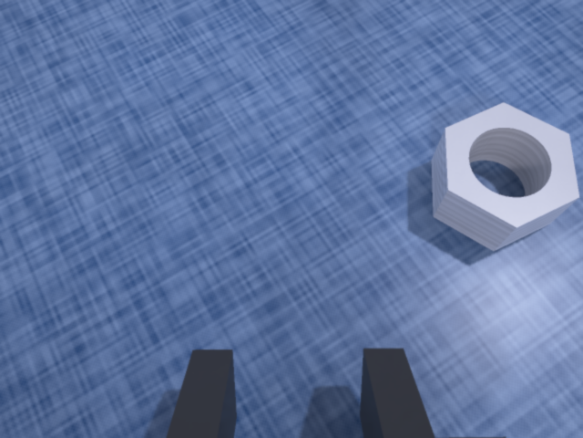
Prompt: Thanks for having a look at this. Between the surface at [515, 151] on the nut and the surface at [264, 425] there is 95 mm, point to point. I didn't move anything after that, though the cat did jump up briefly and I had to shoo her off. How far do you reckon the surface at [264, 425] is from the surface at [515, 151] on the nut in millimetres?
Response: The surface at [515, 151] on the nut and the surface at [264, 425] are 95 mm apart.

